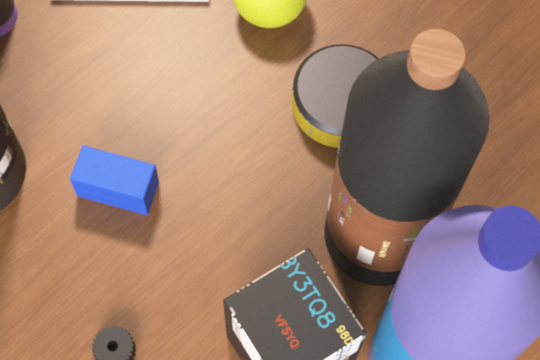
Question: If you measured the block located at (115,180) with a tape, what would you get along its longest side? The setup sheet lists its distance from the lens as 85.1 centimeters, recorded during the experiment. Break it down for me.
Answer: Distance ≈ 85.1 cm, as given
Edges: (73, 168), (155, 191)
Size in the image = √((155 - 73)² + (191 - 168)²) = 85 px
Focal length ≈ 1060 px
Real size = distance · size in the image / focal length = 85.1 · 85 / 1060 = 6.8 cm
